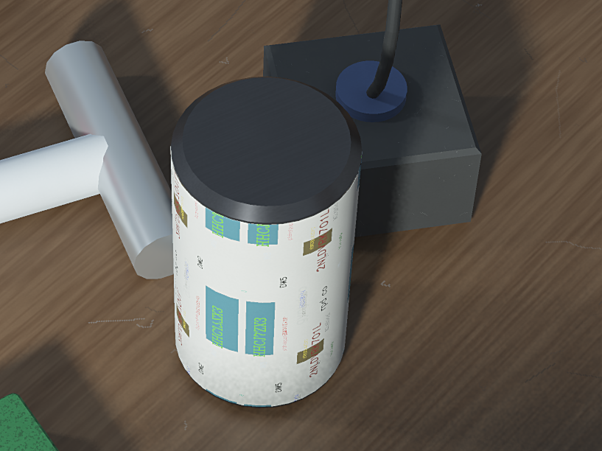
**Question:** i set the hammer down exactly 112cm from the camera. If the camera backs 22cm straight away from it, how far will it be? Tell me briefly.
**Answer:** It works out to 134cm.

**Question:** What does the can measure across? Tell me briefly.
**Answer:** The span of the can from edge to edge is 8.7cm.

